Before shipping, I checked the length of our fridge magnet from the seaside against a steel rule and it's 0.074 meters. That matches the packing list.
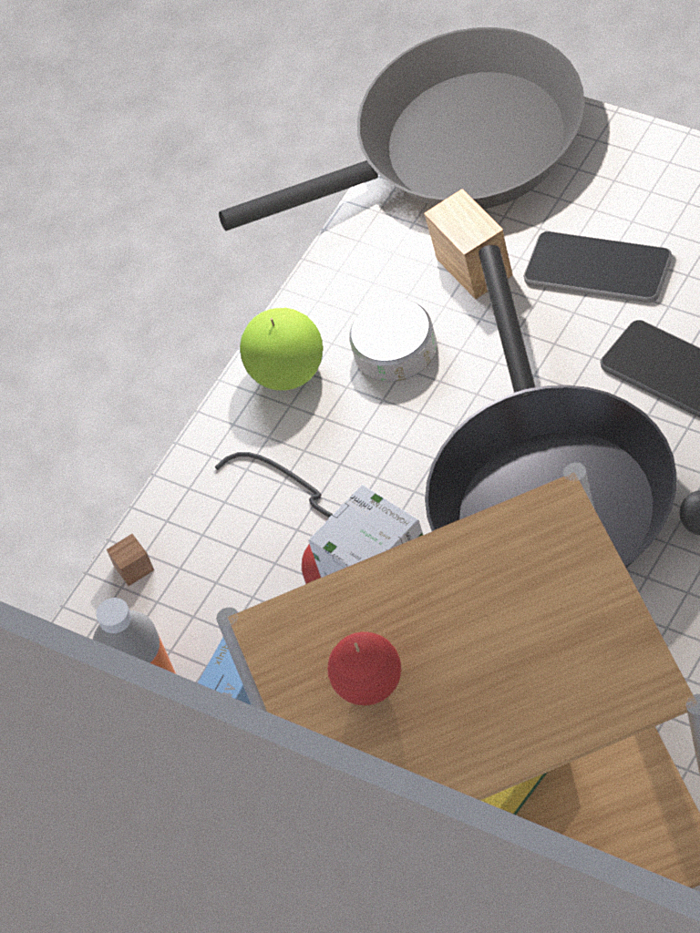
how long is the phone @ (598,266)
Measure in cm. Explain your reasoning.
Distance from the camera ≈ 308.7 cm
Endpoints: (529, 257), (666, 276)
Apparent span = sqrt((666 - 529)^2 + (276 - 257)^2) = 138 px
Focal length ≈ 3070 px
True span = distance from the camera * apparent span / focal length = 308.7 * 138 / 3070 = 13.9 cm
